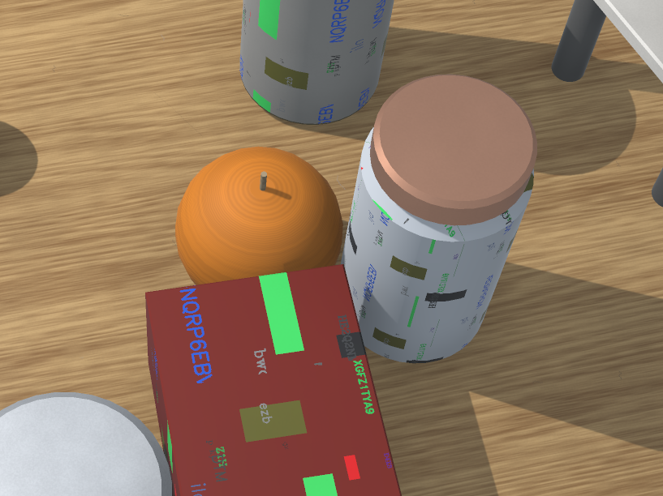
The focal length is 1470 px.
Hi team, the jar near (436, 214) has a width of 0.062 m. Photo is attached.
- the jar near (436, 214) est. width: 0.062 m
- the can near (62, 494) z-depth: 0.552 m
